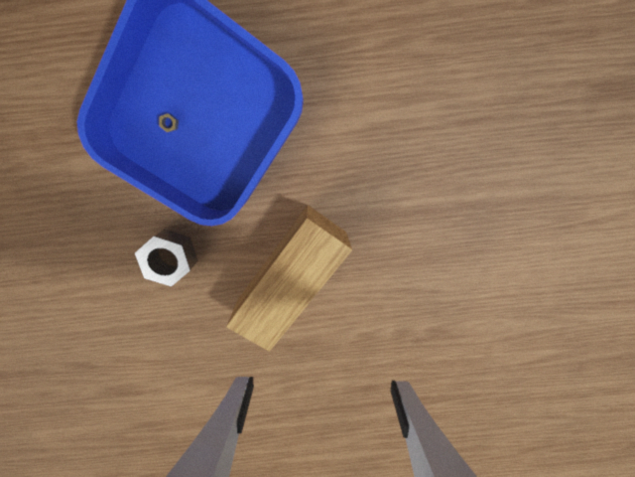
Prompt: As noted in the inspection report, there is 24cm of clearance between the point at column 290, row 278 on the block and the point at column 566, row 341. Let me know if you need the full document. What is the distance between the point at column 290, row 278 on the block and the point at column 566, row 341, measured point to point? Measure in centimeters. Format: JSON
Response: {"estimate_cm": 24}

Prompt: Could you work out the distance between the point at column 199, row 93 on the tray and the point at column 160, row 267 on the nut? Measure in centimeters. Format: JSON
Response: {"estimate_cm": 12}

